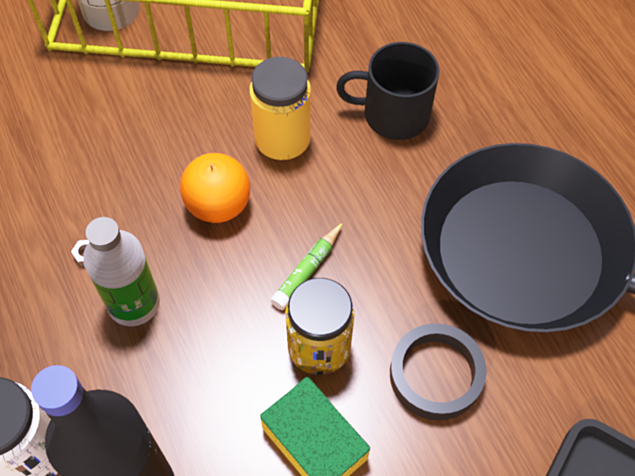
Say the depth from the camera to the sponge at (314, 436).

80.4 cm.

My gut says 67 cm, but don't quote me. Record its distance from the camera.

80.4 cm.

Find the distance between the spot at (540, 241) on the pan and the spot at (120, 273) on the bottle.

47.3 cm.

